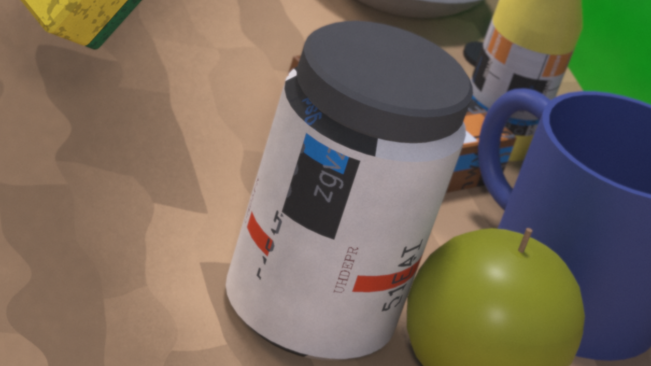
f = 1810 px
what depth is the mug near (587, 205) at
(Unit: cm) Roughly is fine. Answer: 74 cm
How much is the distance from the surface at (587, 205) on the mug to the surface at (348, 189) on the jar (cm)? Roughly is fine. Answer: 12 cm
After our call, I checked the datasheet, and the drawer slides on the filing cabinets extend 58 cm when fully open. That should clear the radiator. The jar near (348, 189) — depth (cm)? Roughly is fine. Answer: 67 cm
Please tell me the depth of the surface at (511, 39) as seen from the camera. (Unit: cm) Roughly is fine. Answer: 87 cm
